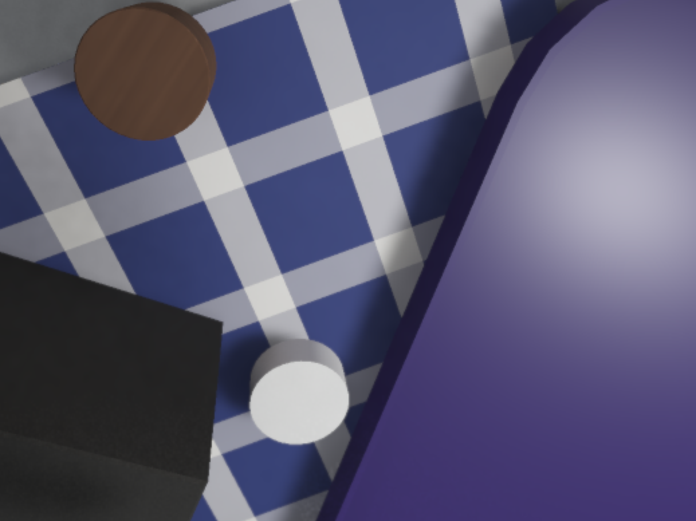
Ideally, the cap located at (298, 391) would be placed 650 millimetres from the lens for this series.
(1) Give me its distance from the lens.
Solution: Approx. 228 millimetres
